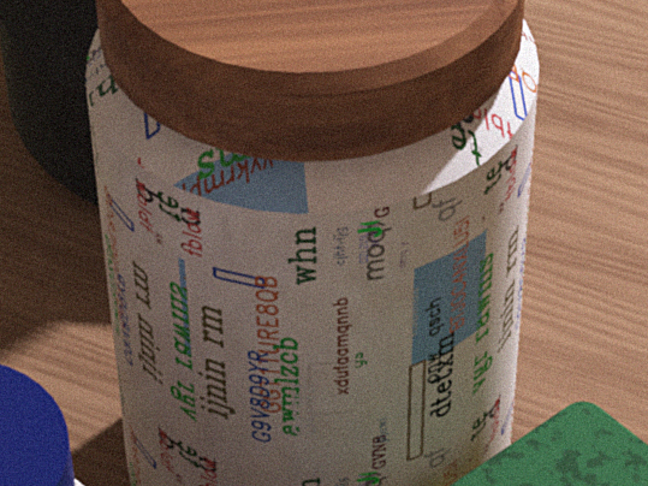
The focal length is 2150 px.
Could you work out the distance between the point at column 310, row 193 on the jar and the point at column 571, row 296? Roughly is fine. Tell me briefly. Roughly 12 centimetres.
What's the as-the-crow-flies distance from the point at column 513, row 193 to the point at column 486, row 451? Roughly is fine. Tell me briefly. Roughly 5 centimetres.
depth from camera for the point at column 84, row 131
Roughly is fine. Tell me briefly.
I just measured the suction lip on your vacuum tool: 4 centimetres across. The depth is 40 centimetres.
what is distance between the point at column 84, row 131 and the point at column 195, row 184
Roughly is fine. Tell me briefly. About 11 centimetres.
